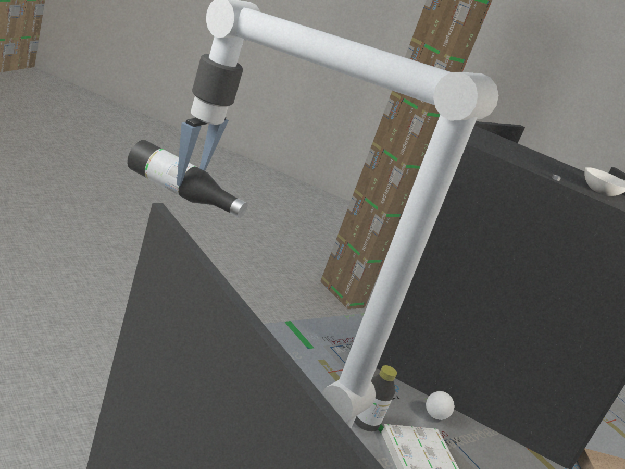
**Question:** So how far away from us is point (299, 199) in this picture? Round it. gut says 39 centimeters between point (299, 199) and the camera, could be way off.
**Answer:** About 427 centimeters from the camera.

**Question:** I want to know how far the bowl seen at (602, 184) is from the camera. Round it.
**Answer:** 129 centimeters, roughly.

